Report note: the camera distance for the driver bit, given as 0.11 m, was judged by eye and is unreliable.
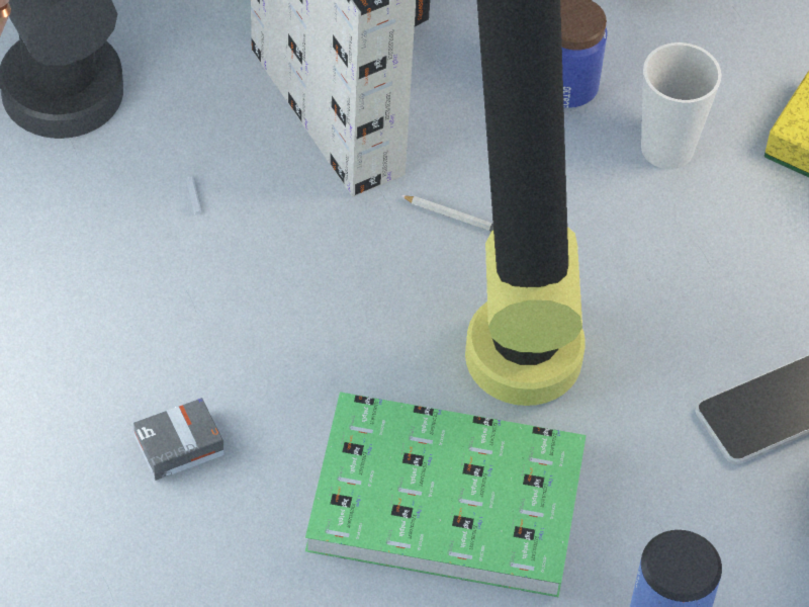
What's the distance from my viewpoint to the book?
Somewhere near 2.18 m.

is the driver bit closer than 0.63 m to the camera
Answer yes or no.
No

